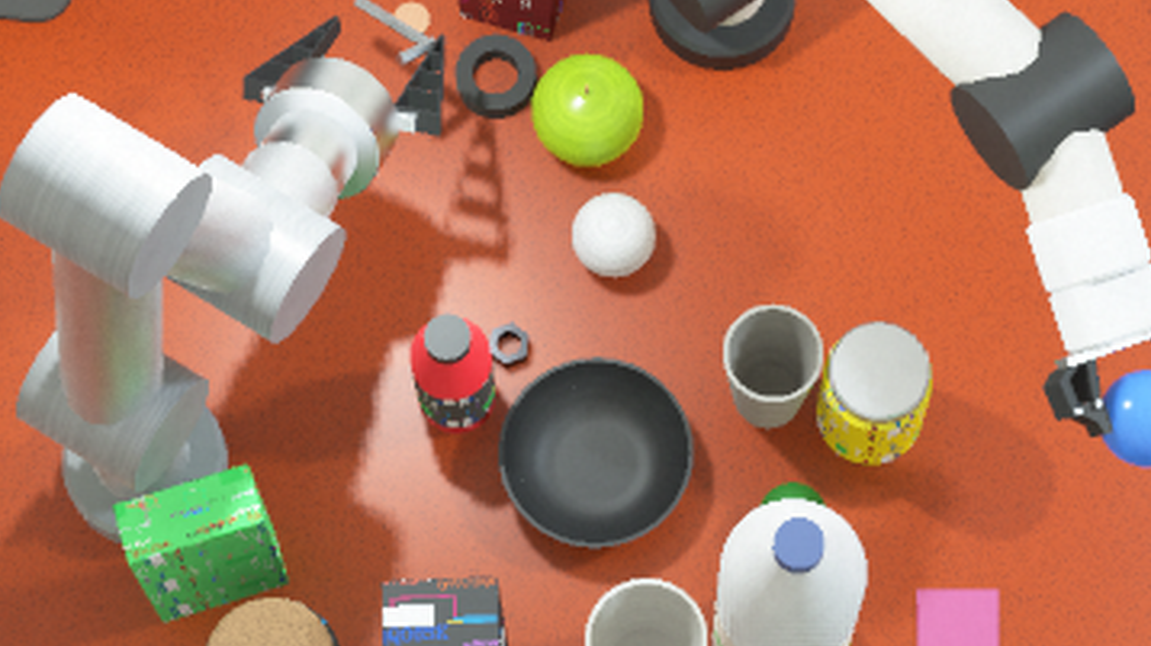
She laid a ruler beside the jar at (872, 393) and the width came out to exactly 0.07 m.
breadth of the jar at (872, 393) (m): 0.07
